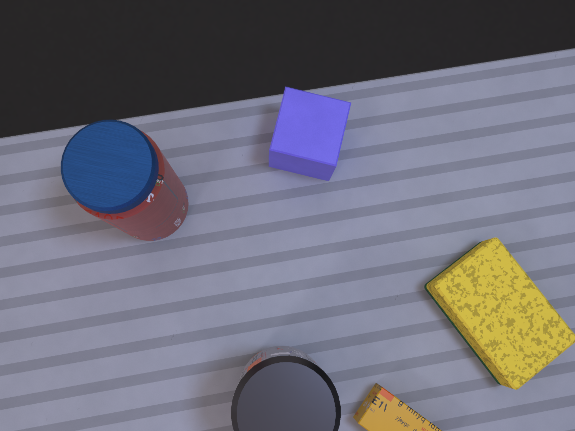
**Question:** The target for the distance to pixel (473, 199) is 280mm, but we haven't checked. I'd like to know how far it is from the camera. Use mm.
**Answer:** 516mm

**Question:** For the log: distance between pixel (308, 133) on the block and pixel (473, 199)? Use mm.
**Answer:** 170mm

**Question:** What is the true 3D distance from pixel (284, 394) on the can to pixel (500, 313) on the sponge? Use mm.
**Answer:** 203mm

